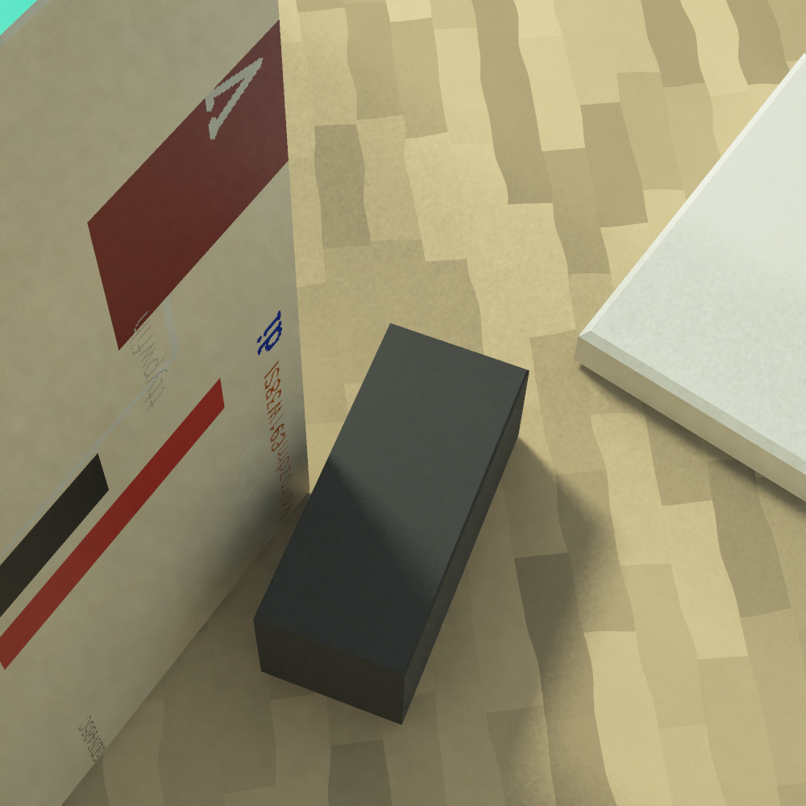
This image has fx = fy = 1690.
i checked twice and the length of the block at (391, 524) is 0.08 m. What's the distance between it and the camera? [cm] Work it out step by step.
Real size ≈ 8.0 cm (from the question)
Edge pixels: (319, 692), (458, 346)
Size in the image = √((458 - 319)² + (692 - 346)²) = 373 px
Depth = focal length × real size / size in the image = 1690 × 8.0 / 373 = 36.2 cm
